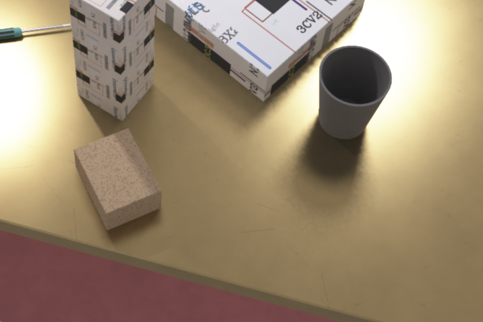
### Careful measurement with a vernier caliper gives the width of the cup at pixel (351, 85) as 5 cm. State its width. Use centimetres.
5 cm

